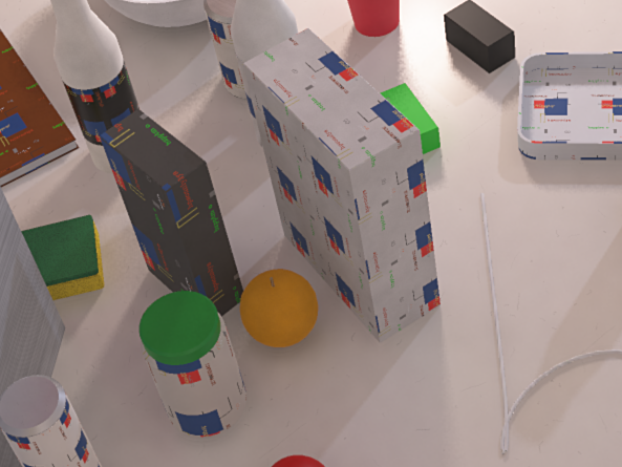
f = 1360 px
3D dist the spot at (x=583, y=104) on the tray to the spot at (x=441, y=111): 0.13 meters
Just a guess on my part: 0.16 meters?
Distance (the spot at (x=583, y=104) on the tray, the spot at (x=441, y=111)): 0.13 meters
